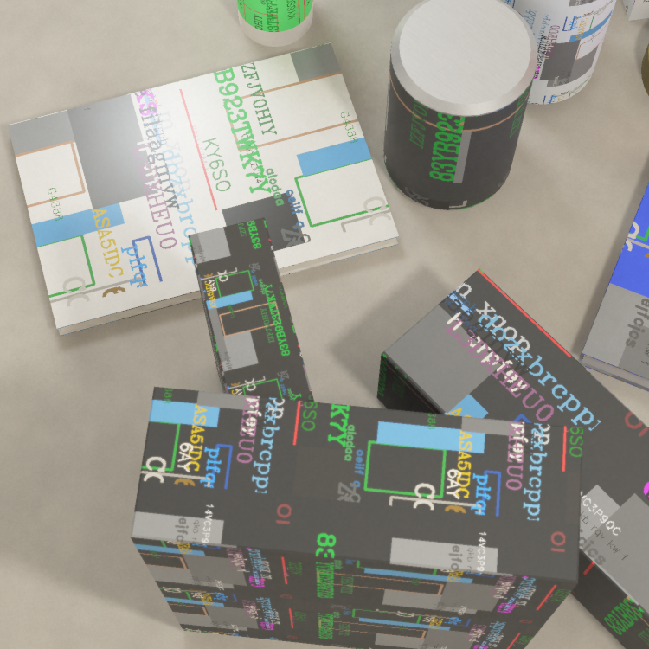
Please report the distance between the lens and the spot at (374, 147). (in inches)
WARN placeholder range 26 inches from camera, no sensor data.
31.1 inches.
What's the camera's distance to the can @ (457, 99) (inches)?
26.5 inches.
